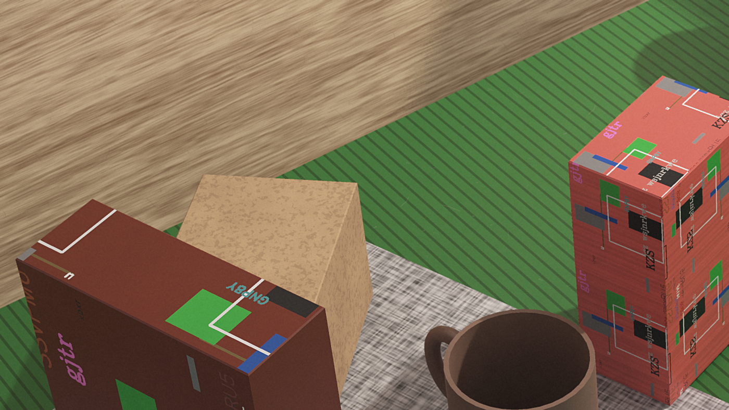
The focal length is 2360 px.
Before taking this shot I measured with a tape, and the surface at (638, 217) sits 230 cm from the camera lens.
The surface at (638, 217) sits 230 cm from the camera.
